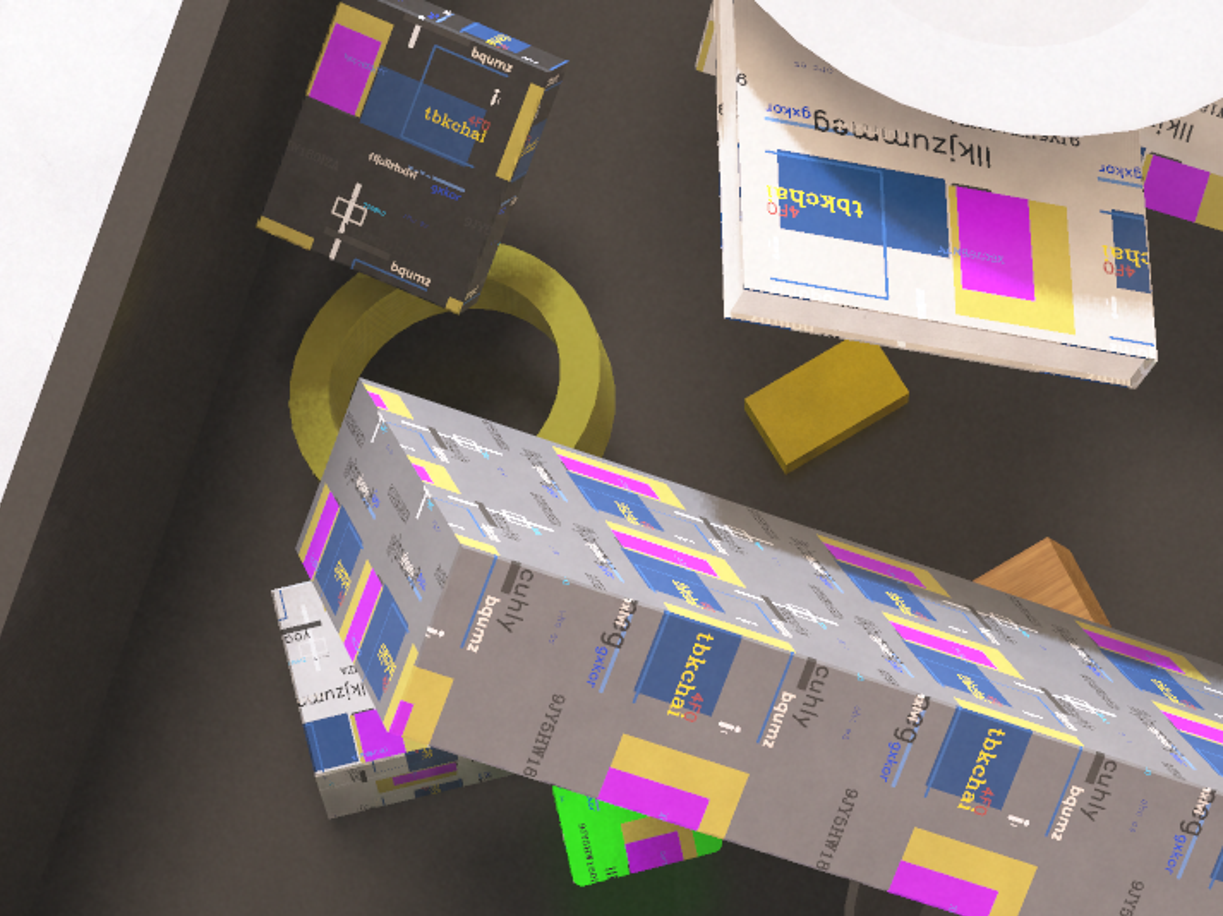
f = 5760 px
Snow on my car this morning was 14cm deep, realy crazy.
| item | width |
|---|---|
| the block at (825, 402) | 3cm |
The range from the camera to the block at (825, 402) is 207cm.
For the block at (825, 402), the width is 3cm.
